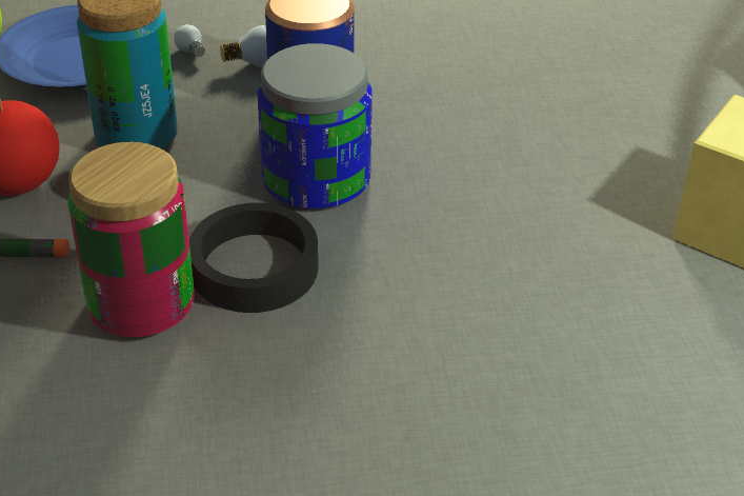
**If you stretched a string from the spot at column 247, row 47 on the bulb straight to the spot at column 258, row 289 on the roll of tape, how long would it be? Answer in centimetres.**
Approximately 31.7 centimeters.

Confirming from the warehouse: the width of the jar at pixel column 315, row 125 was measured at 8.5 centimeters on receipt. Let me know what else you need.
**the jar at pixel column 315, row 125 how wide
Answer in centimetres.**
8.5 centimeters wide.

